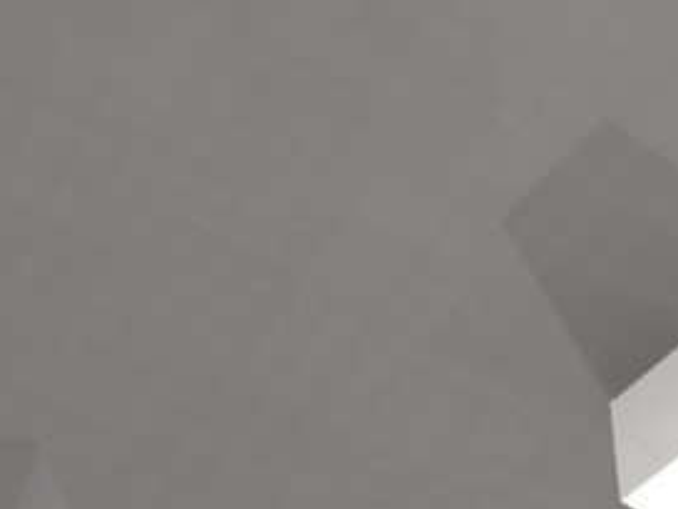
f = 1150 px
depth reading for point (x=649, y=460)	16 centimeters
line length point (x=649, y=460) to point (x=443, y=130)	5.5 centimeters
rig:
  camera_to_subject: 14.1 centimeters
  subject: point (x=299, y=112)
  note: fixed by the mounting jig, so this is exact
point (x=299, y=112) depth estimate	14.1 centimeters
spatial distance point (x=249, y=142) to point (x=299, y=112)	0.8 centimeters
